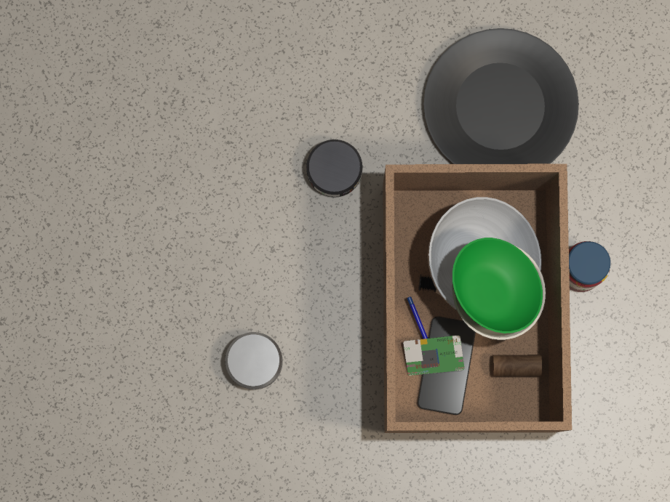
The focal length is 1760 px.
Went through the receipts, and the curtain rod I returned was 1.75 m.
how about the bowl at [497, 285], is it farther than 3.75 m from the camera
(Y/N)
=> N
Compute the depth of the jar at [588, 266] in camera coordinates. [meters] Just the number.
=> 2.57
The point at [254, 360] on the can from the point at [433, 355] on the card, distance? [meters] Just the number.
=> 0.27
